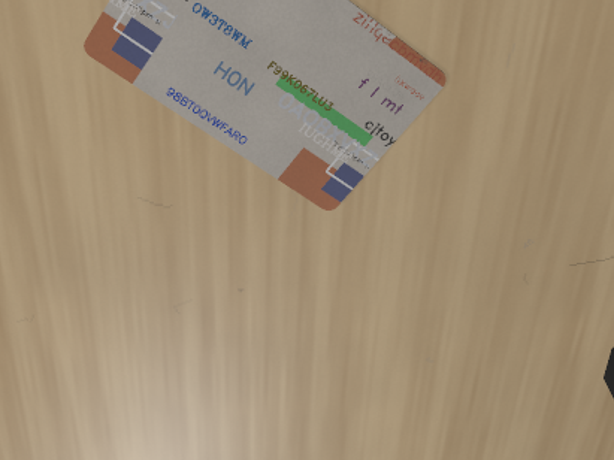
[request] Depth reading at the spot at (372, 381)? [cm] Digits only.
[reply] 25.5
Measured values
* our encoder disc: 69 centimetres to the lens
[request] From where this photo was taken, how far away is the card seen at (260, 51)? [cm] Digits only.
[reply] 19.2
